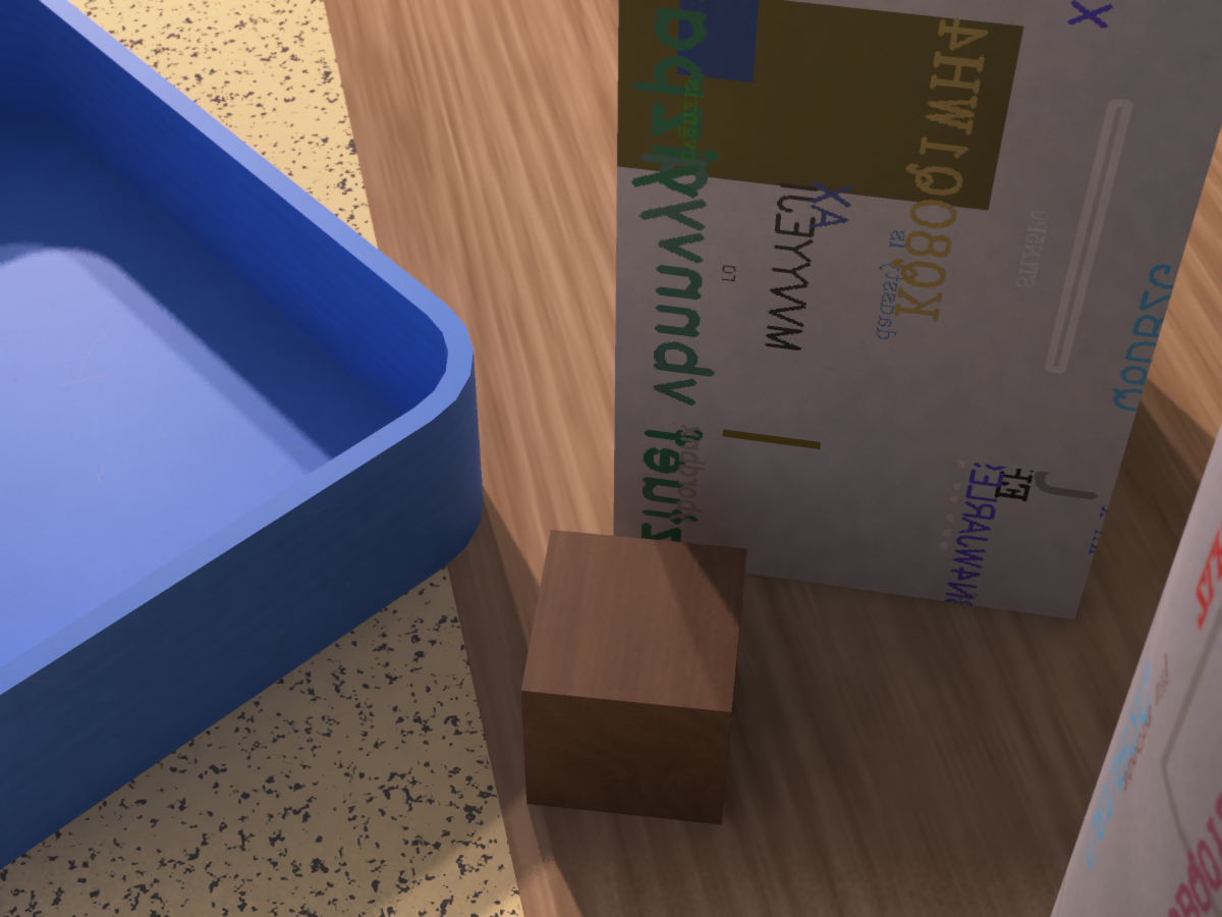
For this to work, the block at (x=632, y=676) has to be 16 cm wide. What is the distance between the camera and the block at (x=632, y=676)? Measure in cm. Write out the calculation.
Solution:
Physical span ≈ 2.9 cm
Opposite edges: (525, 666), (733, 686)
Apparent span = √((733 − 525)² + (686 − 666)²) = 209 px
Focal length ≈ 1960 px
Distance = focal length × physical span / apparent span = 1960 × 2.9 / 209 = 27.2 cm
